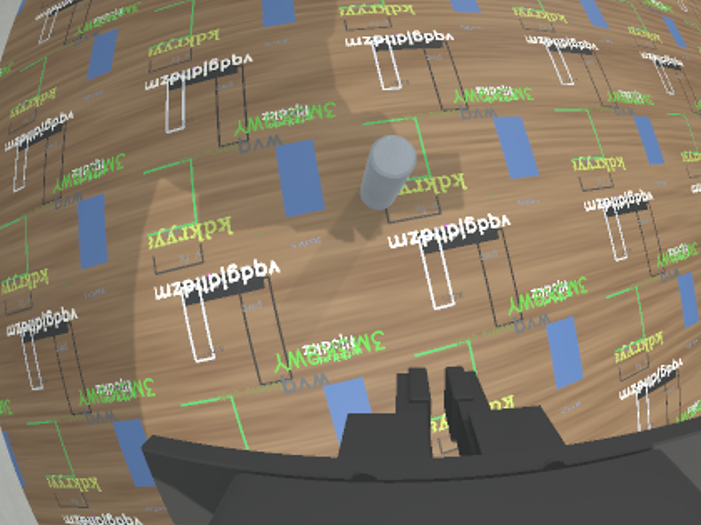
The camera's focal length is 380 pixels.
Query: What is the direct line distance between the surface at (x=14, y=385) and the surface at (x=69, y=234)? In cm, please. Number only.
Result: 13.9
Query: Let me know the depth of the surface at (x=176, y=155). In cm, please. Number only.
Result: 24.6
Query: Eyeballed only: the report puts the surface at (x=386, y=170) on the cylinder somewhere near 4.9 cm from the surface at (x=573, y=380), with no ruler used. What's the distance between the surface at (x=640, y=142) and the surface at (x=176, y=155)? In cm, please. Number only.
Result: 39.6
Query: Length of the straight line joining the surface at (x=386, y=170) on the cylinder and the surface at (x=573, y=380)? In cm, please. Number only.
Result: 21
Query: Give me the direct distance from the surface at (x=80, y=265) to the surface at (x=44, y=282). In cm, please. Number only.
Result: 4.2
